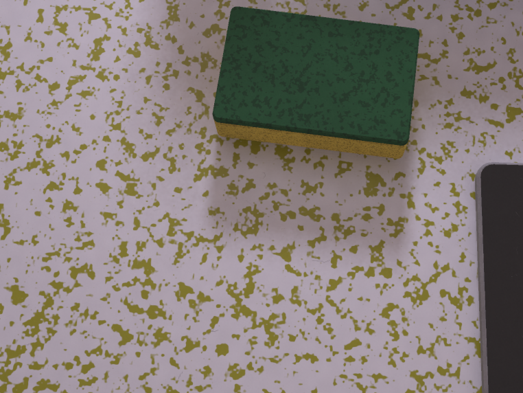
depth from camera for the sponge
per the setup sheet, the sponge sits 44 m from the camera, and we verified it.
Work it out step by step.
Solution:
44 m can't be right, so I'll go by the picture.
Actual span ≈ 11.2 cm
Opposite edges: (220, 70), (413, 94)
Span in the image = √((413 − 220)² + (94 − 70)²) = 194 px
Focal length ≈ 760 px
Distance = focal length × actual span / span in the image = 760 × 11.2 / 194 = 43.9 cm
